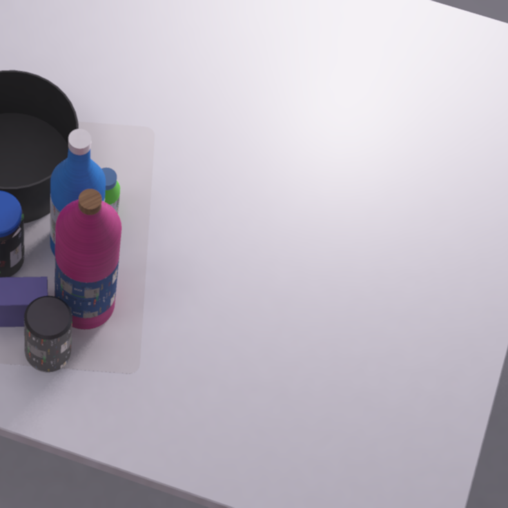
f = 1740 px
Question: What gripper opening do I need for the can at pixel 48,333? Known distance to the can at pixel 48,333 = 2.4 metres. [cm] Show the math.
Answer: Distance from the camera = 240.0 cm, as given
Edges: (24, 333), (71, 333)
Apparent size = 71 - 24 = 47 px
True size = distance from the camera * apparent size / focal length = 240.0 * 47 / 1740 = 6.5 cm
